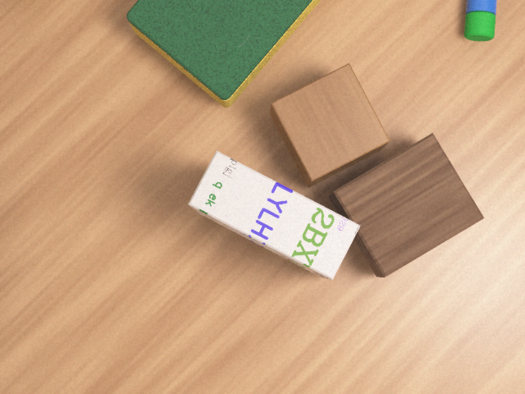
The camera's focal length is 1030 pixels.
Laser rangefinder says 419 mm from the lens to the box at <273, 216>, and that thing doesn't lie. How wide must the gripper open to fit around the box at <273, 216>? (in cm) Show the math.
Depth ~ 41.9 cm (your figure)
Edge pixels: (259, 244), (288, 188)
Size in pixels = sqrt((288 - 259)**2 + (244 - 188)**2) = 63 px
Physical size = depth * size in pixels / focal length = 41.9 * 63 / 1030 = 2.6 cm
